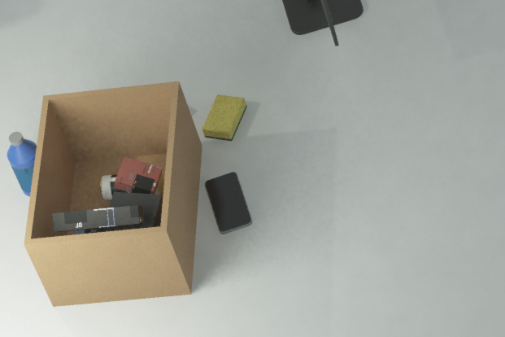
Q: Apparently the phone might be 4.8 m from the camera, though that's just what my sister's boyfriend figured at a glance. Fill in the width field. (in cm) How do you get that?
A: Distance from the camera ≈ 510.0 cm
Opposite edges: (212, 208), (244, 198)
Span in pixels = √((244 - 212)² + (208 - 198)²) = 34 px
Focal length ≈ 2380 px
Actual span = distance from the camera · span in pixels / focal length = 510.0 · 34 / 2380 = 7.3 cm
